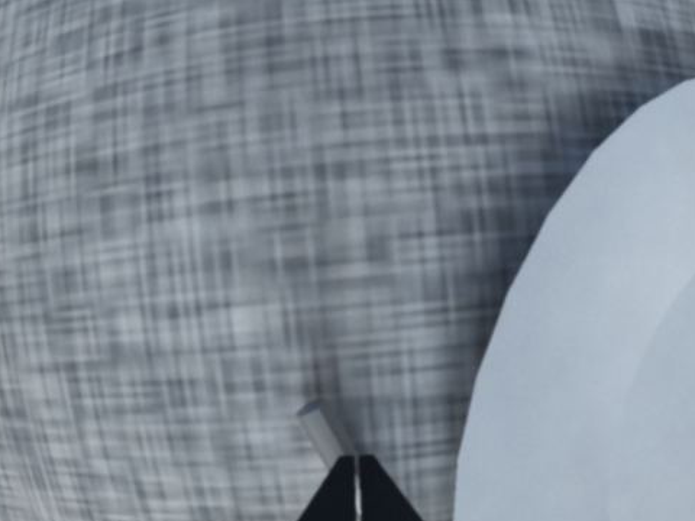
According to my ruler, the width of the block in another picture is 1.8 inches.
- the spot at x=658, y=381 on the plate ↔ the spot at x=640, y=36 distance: 4 inches
